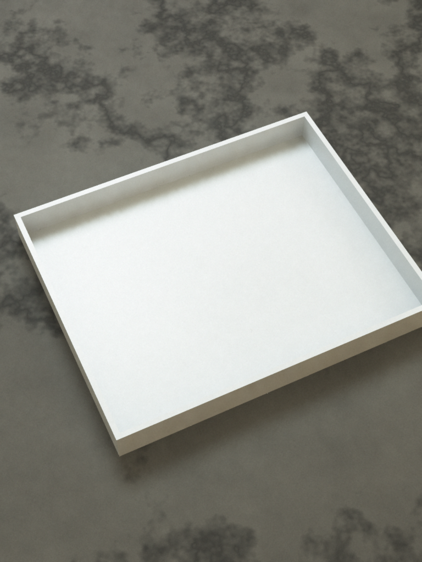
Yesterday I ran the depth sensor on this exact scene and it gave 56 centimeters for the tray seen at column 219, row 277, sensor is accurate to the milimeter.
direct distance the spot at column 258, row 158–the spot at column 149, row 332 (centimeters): 14.3
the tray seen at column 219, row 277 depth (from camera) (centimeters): 56
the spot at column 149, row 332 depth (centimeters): 53.9
